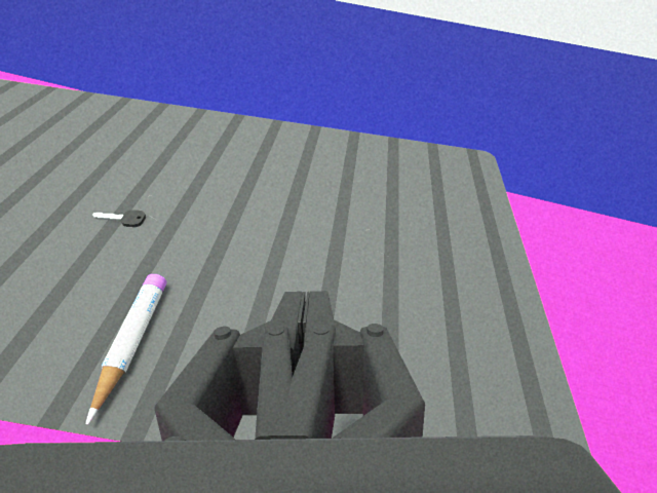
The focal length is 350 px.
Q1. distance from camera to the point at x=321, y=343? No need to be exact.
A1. Roughly 0.09 m from the viewpoint.

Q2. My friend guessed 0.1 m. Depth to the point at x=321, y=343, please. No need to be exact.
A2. 0.09 m, roughly.

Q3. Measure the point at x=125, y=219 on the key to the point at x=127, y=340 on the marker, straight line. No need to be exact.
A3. My estimate is 0.13 m.

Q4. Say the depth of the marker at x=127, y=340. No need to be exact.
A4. About 0.23 m from the camera.

